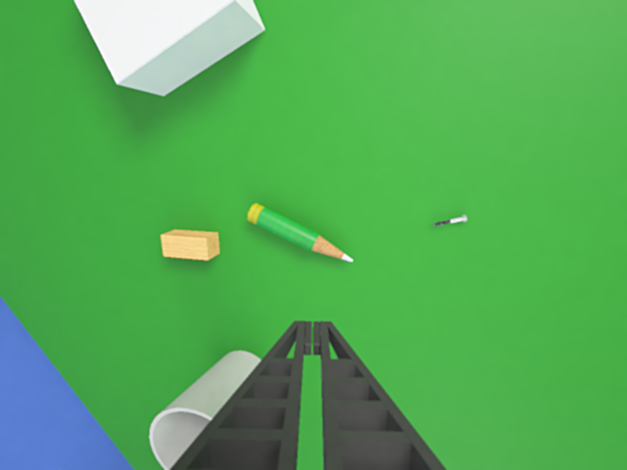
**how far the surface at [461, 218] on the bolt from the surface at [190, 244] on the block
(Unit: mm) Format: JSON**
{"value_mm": 220}

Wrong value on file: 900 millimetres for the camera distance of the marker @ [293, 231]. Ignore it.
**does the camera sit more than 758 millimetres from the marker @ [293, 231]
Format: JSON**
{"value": false}

